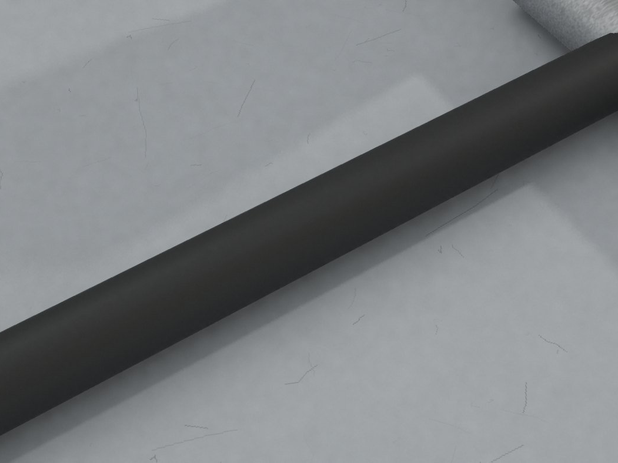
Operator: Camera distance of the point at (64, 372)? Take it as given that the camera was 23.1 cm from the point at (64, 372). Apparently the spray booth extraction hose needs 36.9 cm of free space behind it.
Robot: 23.1 cm
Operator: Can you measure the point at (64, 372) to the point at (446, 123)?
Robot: approx. 11.1 cm
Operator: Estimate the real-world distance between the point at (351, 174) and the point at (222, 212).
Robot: approx. 4 cm
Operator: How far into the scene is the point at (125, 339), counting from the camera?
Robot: approx. 23.5 cm
